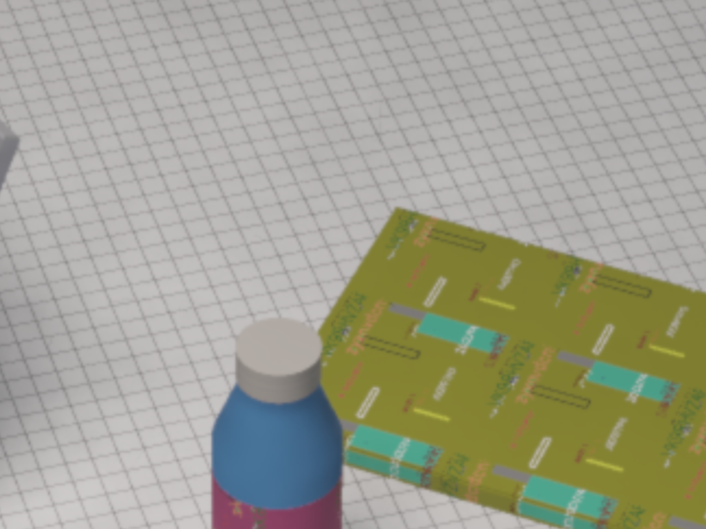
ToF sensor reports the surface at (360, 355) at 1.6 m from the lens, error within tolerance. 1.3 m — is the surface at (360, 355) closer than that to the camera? nope
